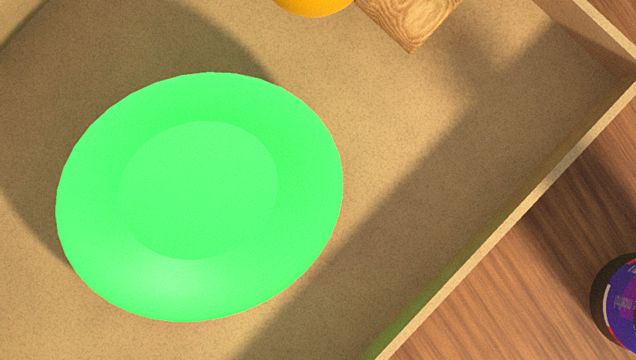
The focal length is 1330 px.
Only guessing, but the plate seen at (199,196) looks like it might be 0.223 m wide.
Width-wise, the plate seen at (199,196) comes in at 0.167 m.
